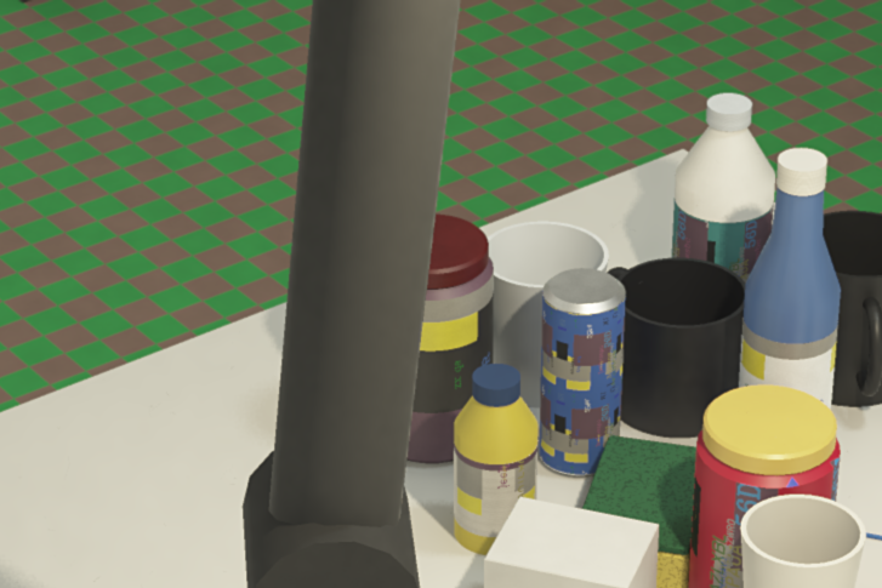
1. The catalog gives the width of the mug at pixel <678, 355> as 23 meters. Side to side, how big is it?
23 meters can't be right. It looks like about 0.08 meters.
